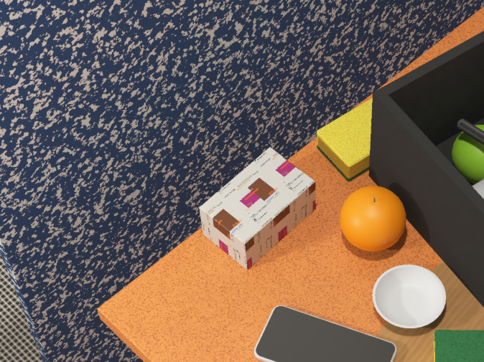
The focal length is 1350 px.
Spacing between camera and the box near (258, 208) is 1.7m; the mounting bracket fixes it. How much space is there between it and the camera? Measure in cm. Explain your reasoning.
Depth: about 170.0 cm (given)
There's nothing to calculate: the depth is 170.0 cm.
